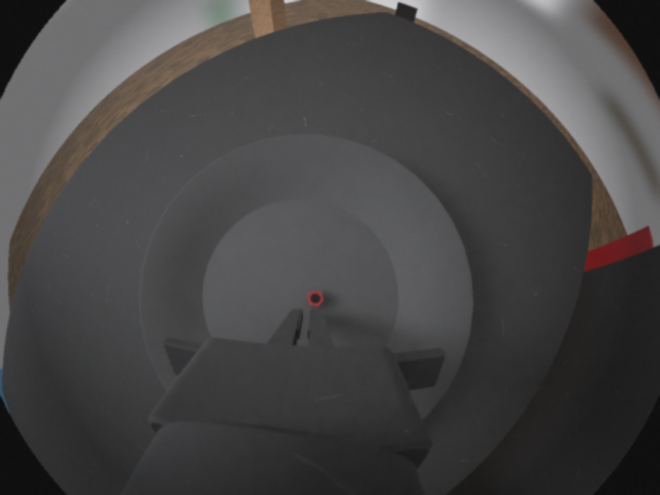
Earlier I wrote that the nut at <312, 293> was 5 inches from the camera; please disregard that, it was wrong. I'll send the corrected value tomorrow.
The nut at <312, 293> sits 5.7 inches from the camera.
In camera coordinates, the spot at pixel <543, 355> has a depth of 5.4 inches.
